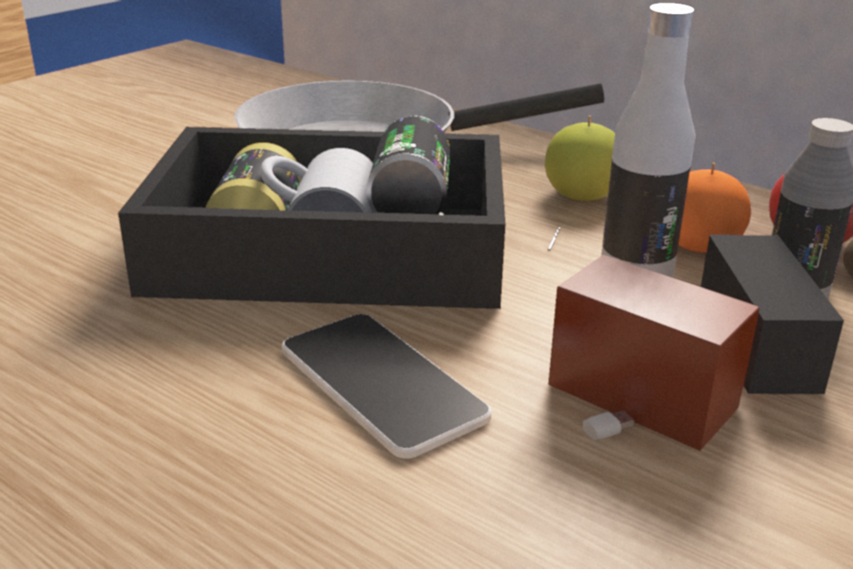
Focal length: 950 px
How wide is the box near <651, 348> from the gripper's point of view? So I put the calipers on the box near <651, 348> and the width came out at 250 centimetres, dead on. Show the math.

250 centimetres can't be right, so I'll go by the picture.
Distance from the camera ≈ 62.9 cm
Endpoints: (554, 320), (742, 383)
Size in pixels = √((742 − 554)² + (383 − 320)²) = 198 px
True size = distance from the camera × size in pixels / focal length = 62.9 × 198 / 950 = 13.1 cm
